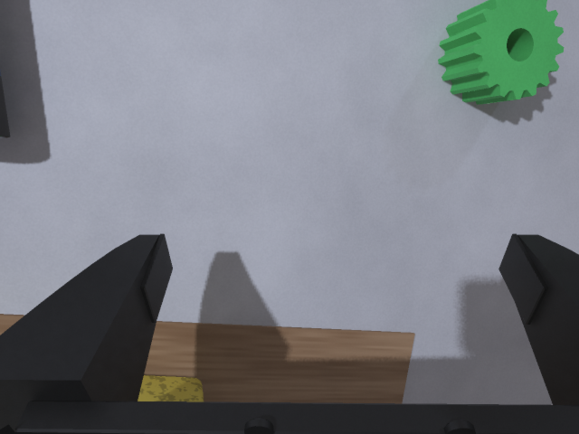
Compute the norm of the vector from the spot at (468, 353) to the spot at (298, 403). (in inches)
5.5
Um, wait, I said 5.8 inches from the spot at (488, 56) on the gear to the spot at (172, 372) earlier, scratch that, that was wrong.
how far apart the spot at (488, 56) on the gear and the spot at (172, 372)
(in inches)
6.2
